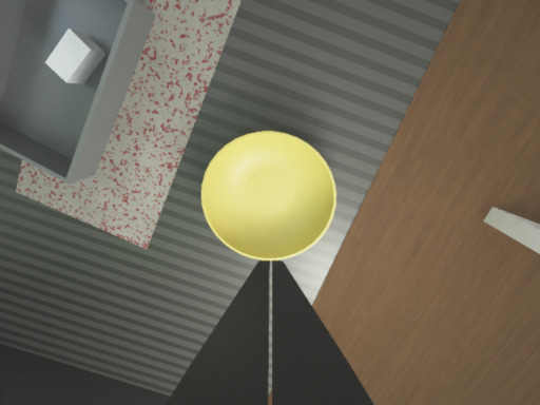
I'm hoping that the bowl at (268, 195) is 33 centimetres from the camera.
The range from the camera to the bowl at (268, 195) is 45 centimetres.
